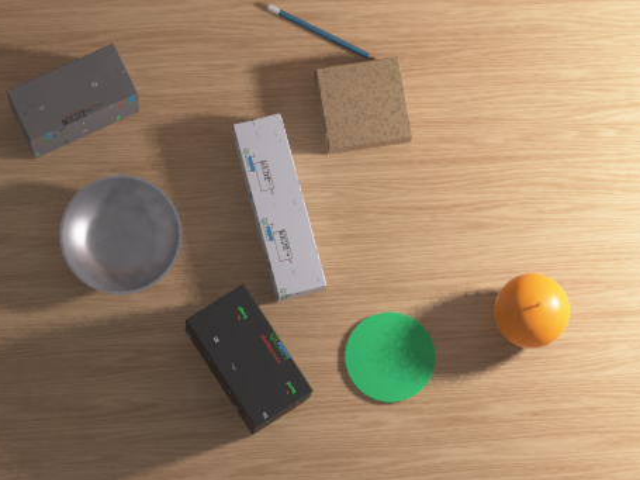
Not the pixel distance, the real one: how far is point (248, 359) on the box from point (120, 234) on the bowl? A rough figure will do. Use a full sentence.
The 3D distance between point (248, 359) on the box and point (120, 234) on the bowl comes to 0.2 metres.

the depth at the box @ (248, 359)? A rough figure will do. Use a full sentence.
Relative to the camera, the box @ (248, 359) sits at a depth of 2.3 metres.

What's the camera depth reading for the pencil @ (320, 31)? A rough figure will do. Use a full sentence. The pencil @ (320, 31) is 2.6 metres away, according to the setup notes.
The depth of the pencil @ (320, 31) is 2.6 metres.

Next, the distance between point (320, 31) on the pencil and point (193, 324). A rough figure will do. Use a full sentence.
Point (320, 31) on the pencil and point (193, 324) are 0.4 metres apart.

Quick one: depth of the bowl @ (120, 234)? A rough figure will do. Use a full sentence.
Along the camera's viewing axis, the bowl @ (120, 234) is 2.5 metres out.

